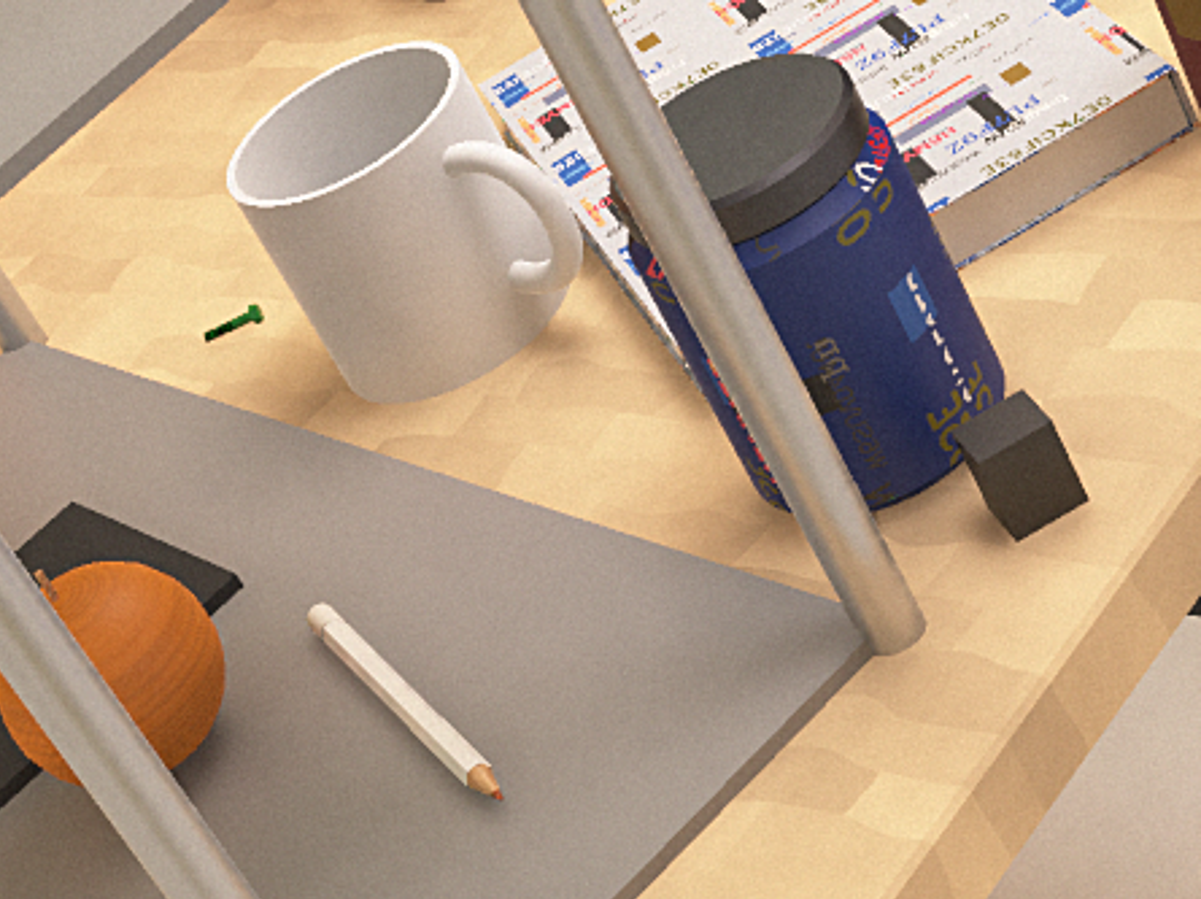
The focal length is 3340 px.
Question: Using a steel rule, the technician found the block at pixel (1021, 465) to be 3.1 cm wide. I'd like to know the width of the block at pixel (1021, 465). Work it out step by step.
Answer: True span = 3.1 cm (your figure)
So the width is 3.1 cm.
